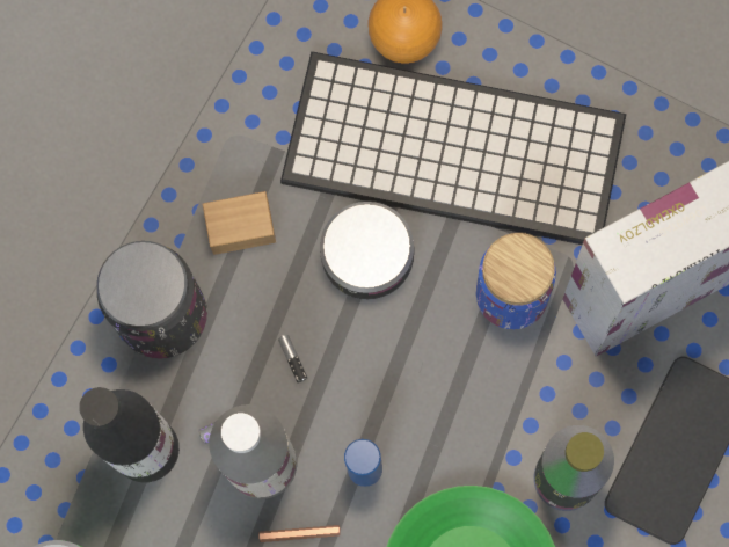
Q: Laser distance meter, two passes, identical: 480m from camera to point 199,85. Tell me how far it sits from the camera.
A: It looks closer to 2.61m, so I'd double-check that 480m.
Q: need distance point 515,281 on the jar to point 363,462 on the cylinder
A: 0.2m
